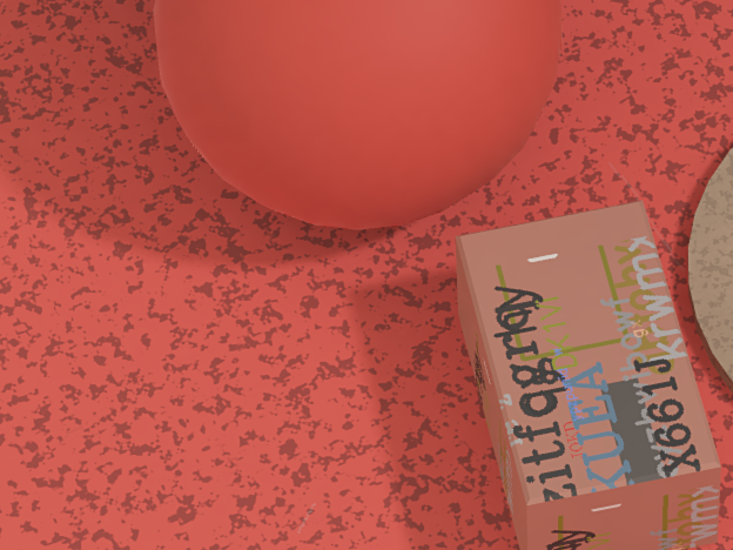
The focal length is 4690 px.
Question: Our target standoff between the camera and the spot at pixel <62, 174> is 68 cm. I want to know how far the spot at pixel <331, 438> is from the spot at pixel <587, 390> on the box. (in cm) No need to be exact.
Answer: Roughly 6 cm.

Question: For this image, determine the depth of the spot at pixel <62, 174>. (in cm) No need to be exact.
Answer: Estimated at 92 cm.

